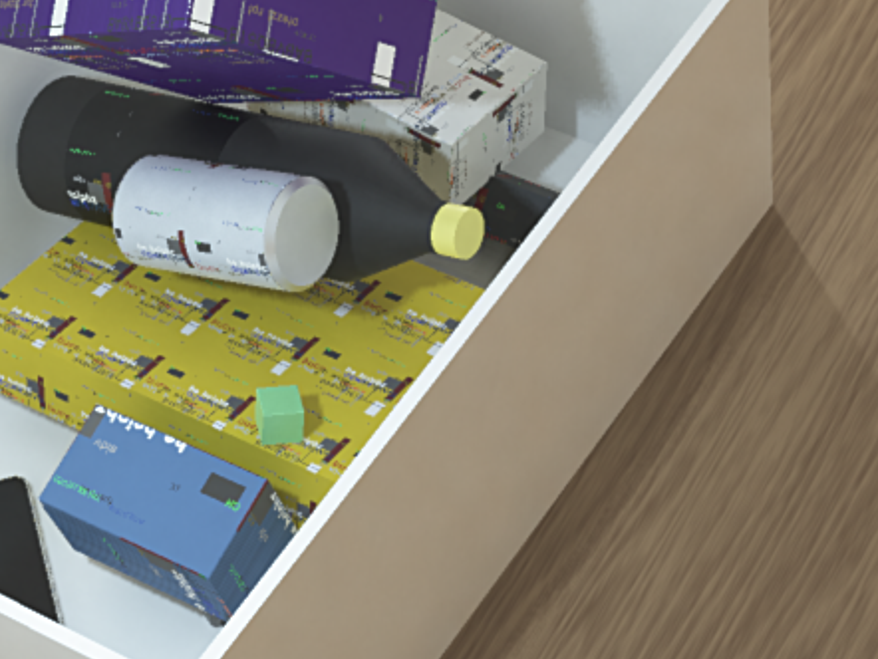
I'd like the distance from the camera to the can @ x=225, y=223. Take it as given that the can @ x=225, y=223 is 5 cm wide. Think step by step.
Actual size = 5.0 cm (as stated)
Edges: (217, 279), (233, 165)
Size in the image = sqrt((233 - 217)^2 + (279 - 165)^2) = 115 px
Focal length ≈ 3180 px
Distance from the camera = focal length * actual size / size in the image = 3180 * 5.0 / 115 = 138.3 cm
